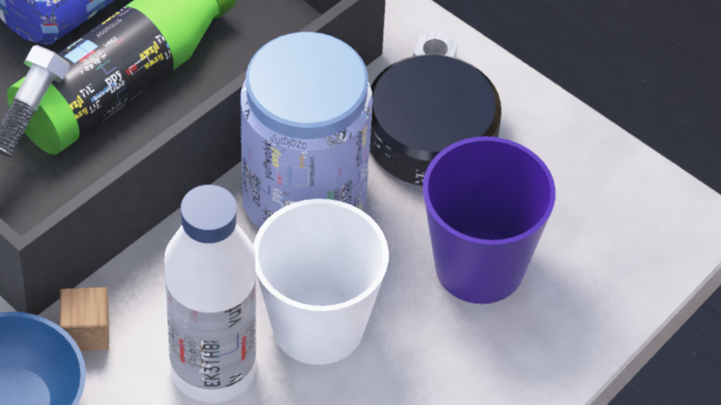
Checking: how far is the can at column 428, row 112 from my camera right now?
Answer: About 1.6 meters.
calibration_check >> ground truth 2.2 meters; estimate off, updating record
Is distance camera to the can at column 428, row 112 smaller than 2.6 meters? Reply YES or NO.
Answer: YES.
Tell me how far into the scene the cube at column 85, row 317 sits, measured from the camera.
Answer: About 2.1 meters.
